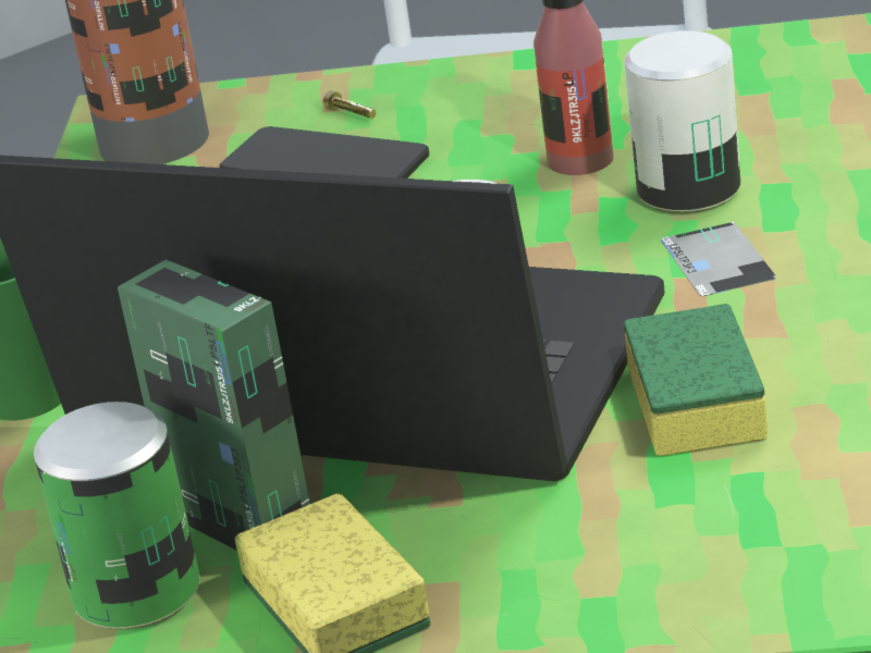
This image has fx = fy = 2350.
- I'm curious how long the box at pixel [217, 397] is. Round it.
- 15 centimeters
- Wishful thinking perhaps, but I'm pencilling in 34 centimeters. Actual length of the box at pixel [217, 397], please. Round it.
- 15 centimeters
